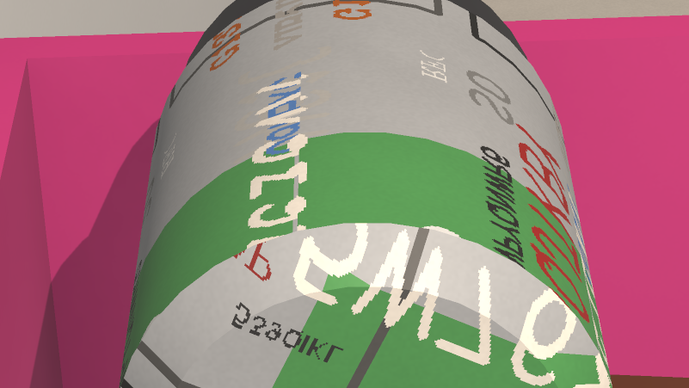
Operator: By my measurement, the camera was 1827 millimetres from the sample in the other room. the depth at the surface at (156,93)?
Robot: 442 millimetres
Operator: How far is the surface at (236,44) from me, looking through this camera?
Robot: 378 millimetres
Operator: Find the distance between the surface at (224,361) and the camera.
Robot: 315 millimetres
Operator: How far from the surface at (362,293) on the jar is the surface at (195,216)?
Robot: 34 millimetres
